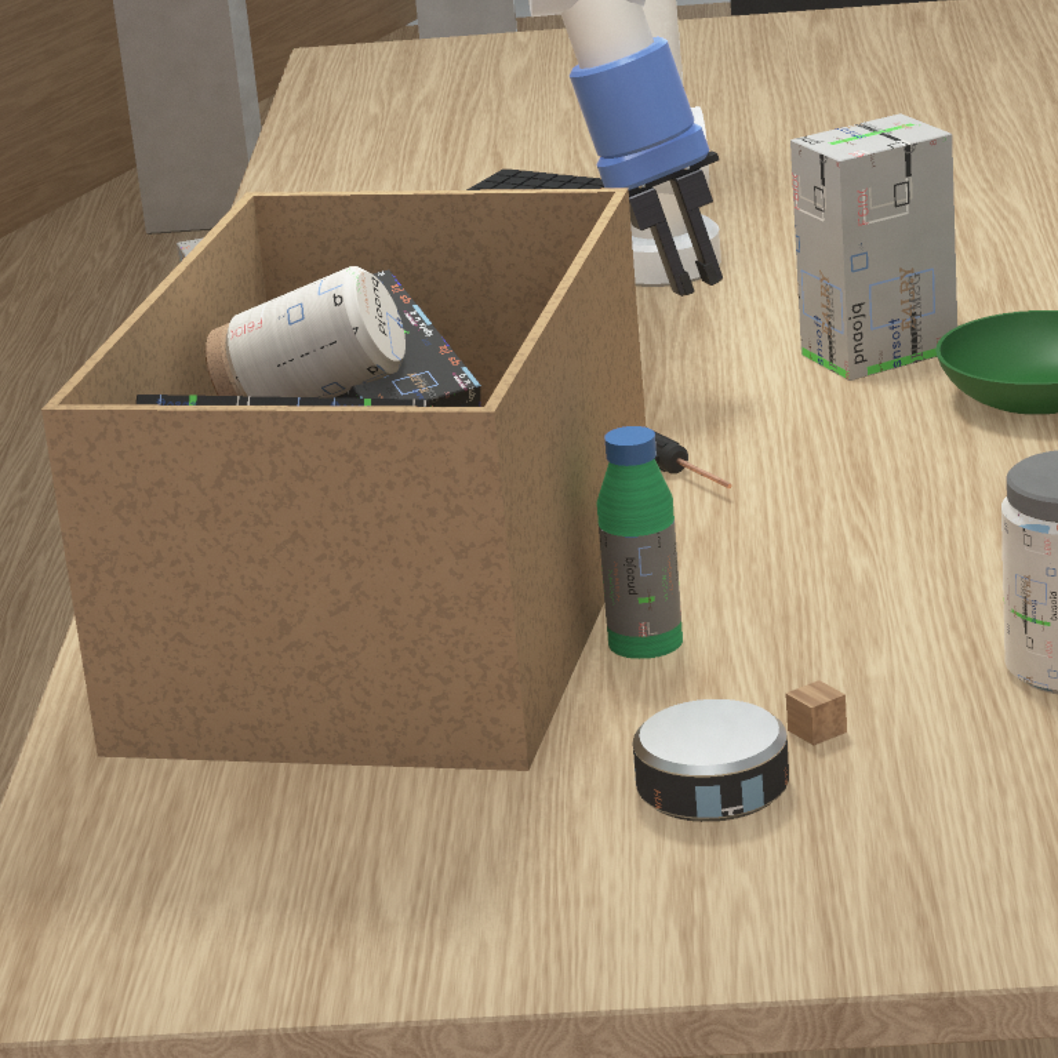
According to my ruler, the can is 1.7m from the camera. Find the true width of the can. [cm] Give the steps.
Depth = 170.0 cm (as stated)
Edges: (635, 760), (788, 760)
Apparent span = 788 - 635 = 153 px
Focal length ~ 3050 px
Real span = depth * apparent span / focal length = 170.0 * 153 / 3050 = 8.5 cm
